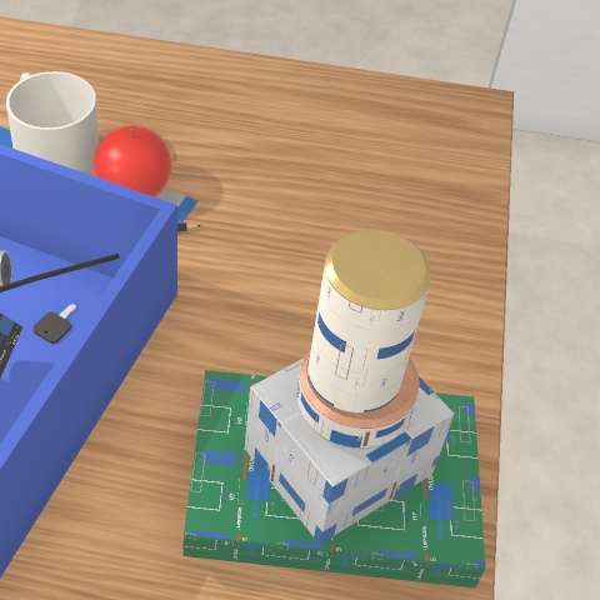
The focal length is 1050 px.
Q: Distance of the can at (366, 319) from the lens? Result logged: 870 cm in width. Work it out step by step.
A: 870 cm can't be right, so I'll go by the picture.
Actual size: about 6.3 cm
Edge pixels: (318, 313), (416, 329)
Size in the image = sqrt((416 - 318)^2 + (329 - 313)^2) = 99 px
Distance = focal length * actual size / size in the image = 1050 * 6.3 / 99 = 66.8 cm
